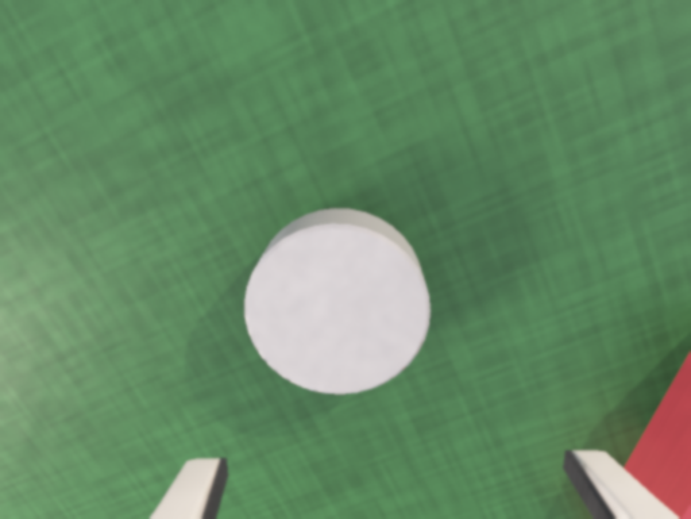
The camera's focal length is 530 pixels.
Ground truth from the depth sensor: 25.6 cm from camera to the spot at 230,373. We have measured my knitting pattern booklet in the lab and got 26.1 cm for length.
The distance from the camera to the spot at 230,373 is 25.6 cm.
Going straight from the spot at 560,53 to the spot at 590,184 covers 5.5 cm.
